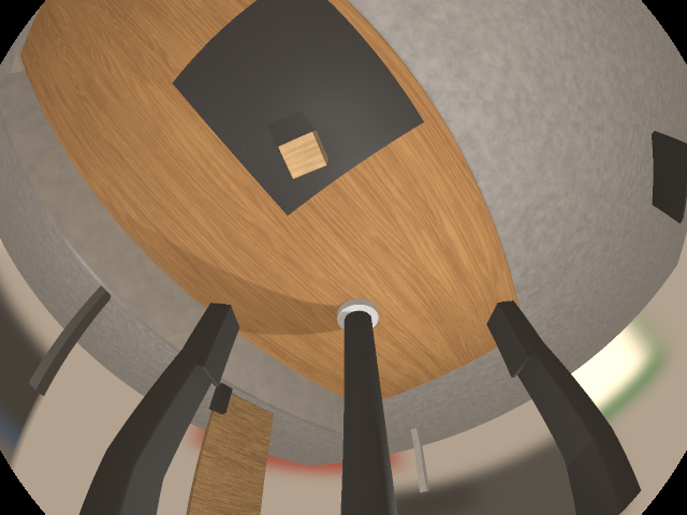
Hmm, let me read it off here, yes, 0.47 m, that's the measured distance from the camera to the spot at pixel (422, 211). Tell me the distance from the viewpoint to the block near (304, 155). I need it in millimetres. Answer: around 356 millimetres
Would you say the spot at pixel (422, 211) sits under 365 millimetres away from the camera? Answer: no
